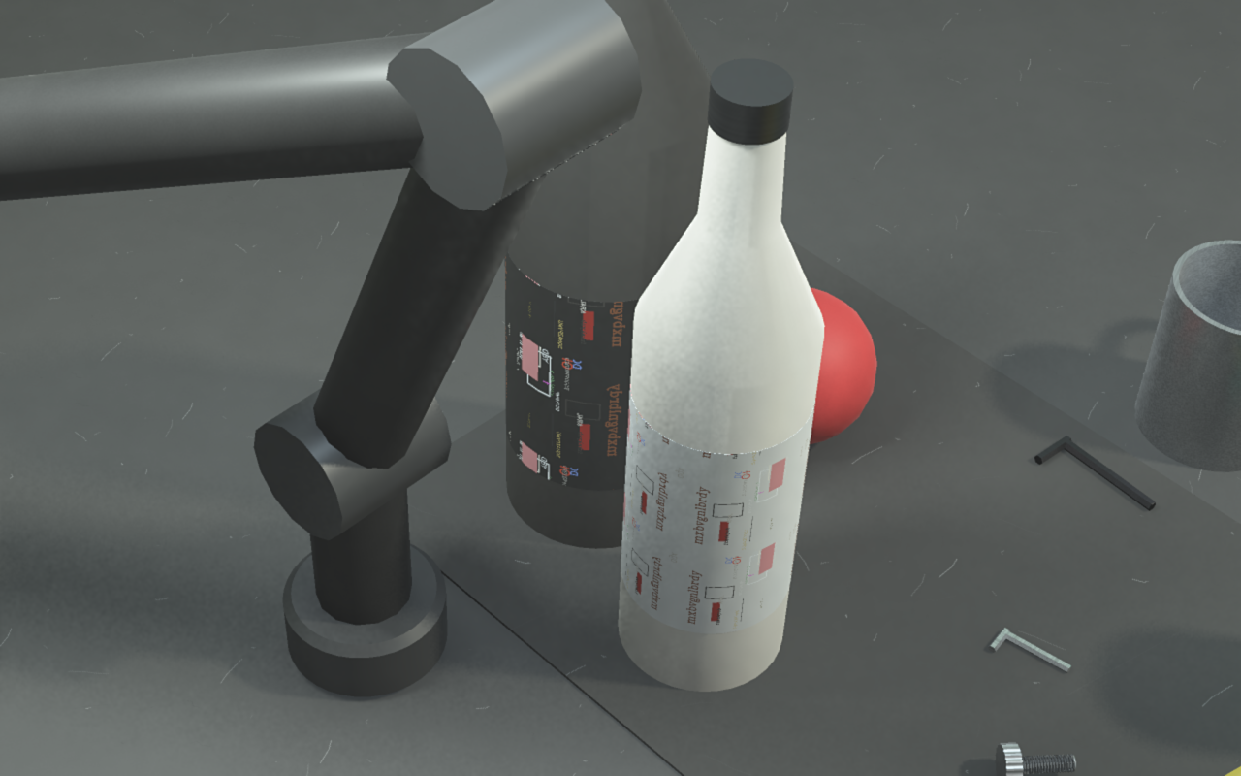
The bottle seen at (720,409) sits 0.786 meters from the camera.
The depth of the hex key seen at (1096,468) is 1.012 meters.
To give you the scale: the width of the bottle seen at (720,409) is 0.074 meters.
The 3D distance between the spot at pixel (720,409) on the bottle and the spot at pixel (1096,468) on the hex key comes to 0.303 meters.
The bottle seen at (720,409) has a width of 0.074 meters.
